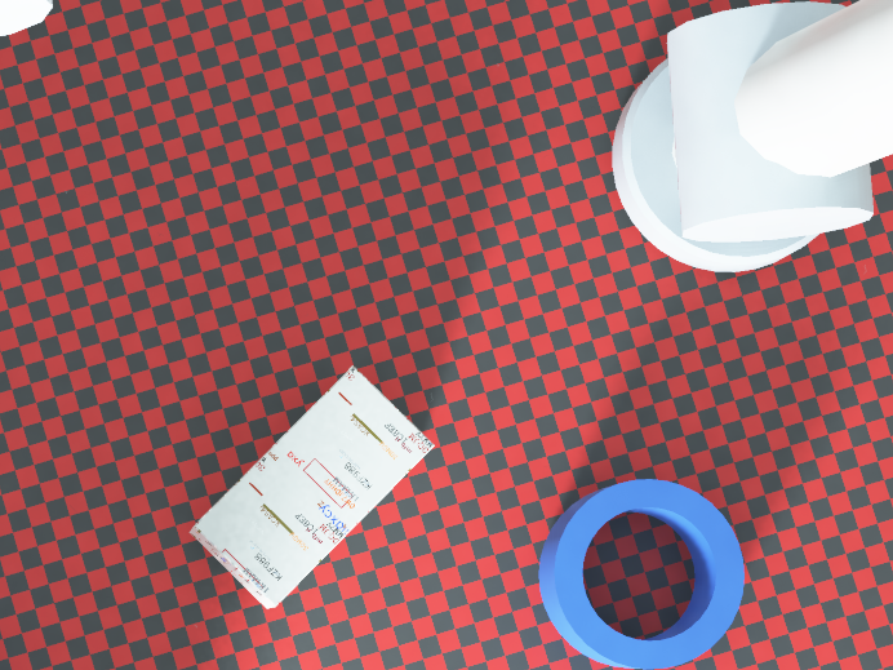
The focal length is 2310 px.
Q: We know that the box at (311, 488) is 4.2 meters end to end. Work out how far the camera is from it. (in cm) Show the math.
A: 4.2 meters can't be right, so I'll go by the picture.
Actual size ≈ 13.0 cm
Endpoints: (230, 571), (393, 405)
Apparent size = sqrt((393 - 230)^2 + (571 - 405)^2) = 233 px
Depth = focal length * actual size / apparent size = 2310 * 13.0 / 233 = 128.9 cm
